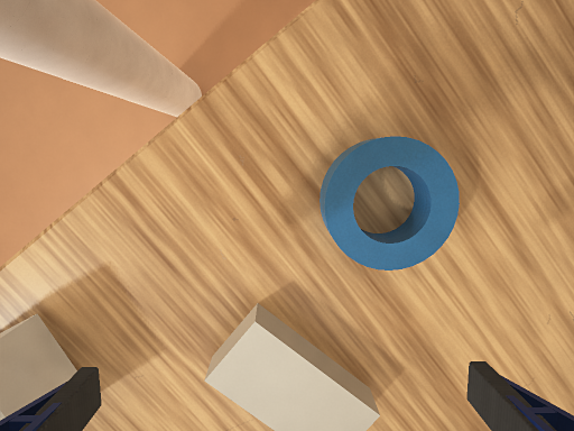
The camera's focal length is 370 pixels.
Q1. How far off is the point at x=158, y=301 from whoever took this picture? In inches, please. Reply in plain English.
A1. It's about 6.9 inches away.

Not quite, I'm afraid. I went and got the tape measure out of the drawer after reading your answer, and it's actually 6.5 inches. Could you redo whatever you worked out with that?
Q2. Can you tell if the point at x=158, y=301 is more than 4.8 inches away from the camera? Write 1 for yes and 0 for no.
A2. 1

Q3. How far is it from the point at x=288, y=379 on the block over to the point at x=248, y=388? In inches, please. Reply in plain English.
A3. Straight line: 0.7 inches.

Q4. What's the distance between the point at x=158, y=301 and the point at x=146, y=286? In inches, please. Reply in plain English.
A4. I get 0.3 inches.

